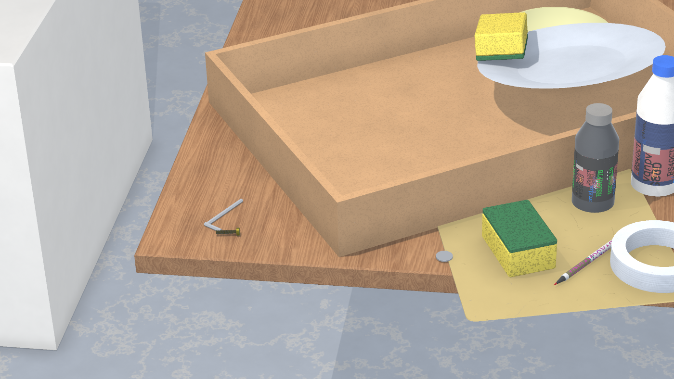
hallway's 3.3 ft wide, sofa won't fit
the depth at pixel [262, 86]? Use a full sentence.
Pixel [262, 86] has a depth from the camera of 7.3 ft.

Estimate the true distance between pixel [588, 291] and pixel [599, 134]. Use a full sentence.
In the real scene, pixel [588, 291] and pixel [599, 134] are separated by 0.6 ft, point to point.

